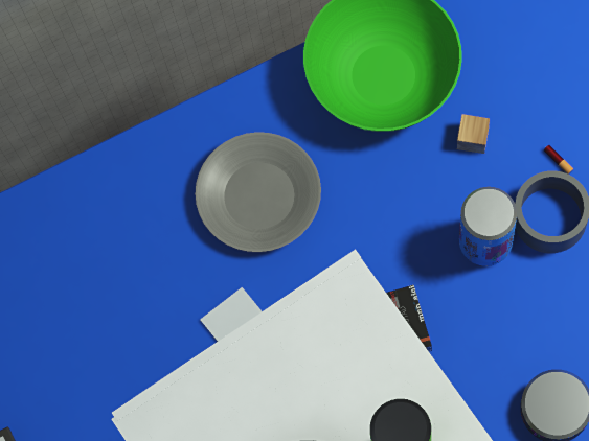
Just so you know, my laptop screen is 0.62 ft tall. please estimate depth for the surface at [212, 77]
10 ft
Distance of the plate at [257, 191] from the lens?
8 ft
